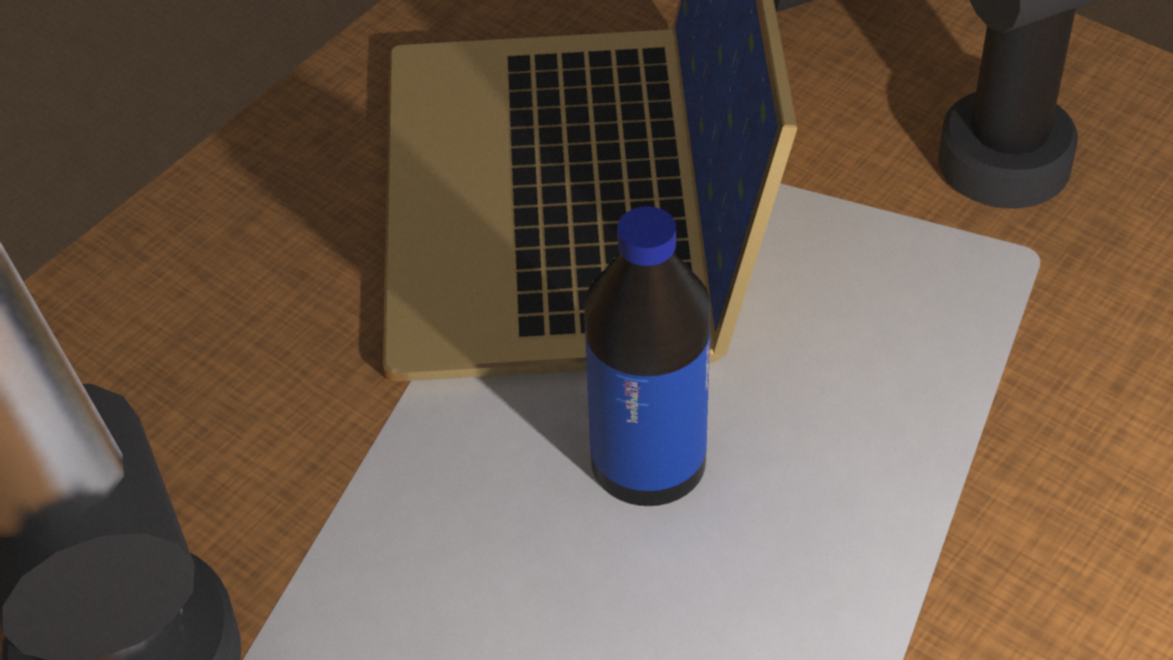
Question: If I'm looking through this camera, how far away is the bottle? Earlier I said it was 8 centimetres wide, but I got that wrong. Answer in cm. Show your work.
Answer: True size ~ 6.6 cm
Opposite edges: (586, 356), (709, 356)
Size in the image = 709 - 586 = 123 px
Focal length ~ 1940 px
Depth = focal length * true size / size in the image = 1940 * 6.6 / 123 = 104.1 cm
